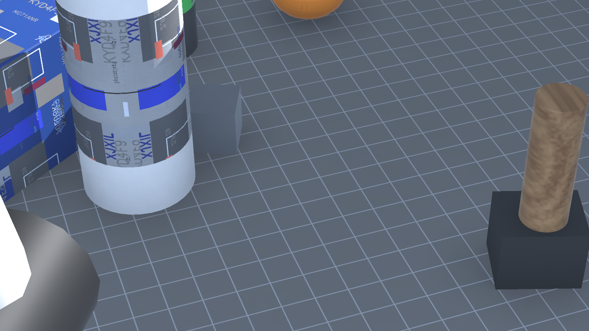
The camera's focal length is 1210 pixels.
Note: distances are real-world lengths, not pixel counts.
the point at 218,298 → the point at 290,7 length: 0.306 m
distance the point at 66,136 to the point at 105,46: 0.138 m
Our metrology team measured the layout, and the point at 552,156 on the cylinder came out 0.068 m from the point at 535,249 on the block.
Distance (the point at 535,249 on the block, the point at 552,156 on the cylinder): 0.068 m
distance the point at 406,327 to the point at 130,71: 0.224 m
